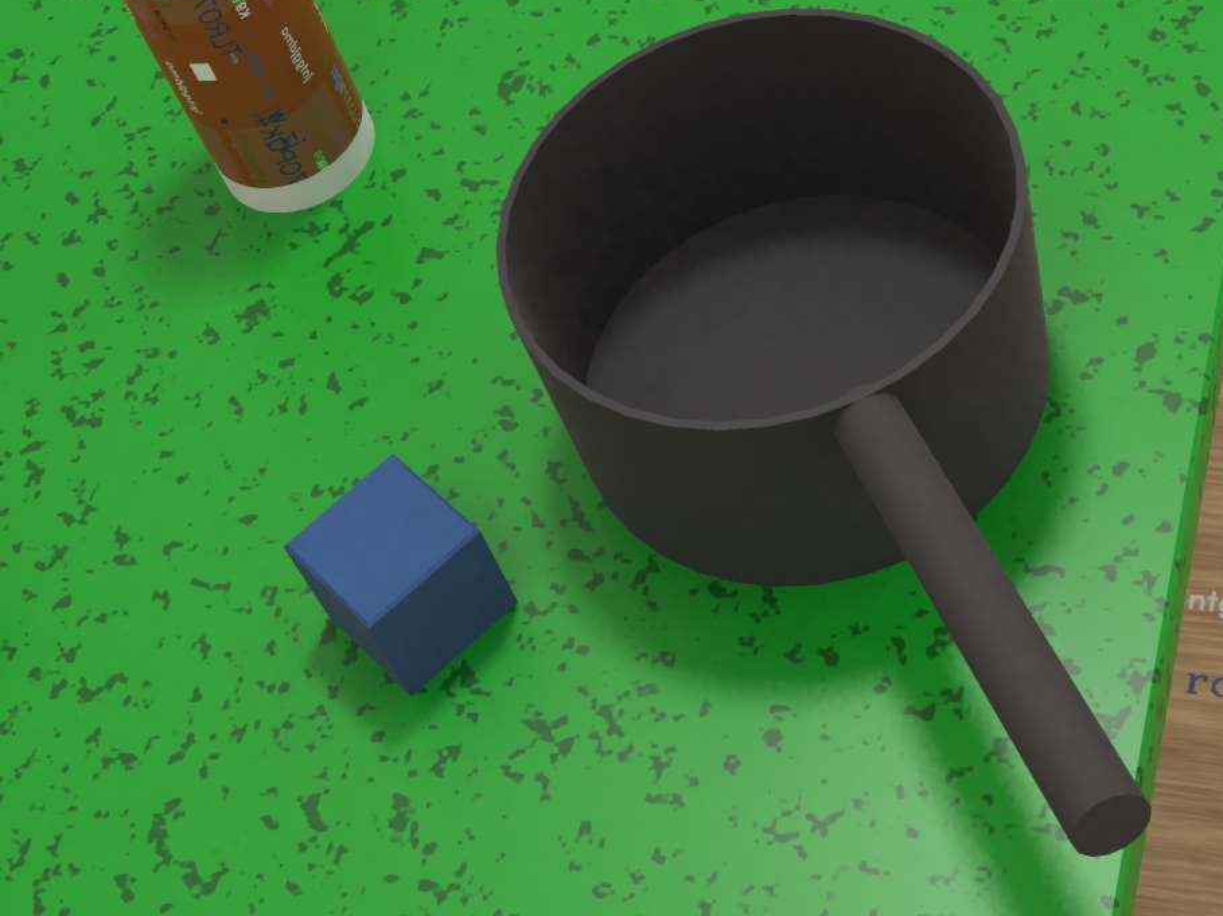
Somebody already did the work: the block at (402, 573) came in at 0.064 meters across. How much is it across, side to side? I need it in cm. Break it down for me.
Actual span: about 6.4 cm (given)
So the width is 6.4 cm.
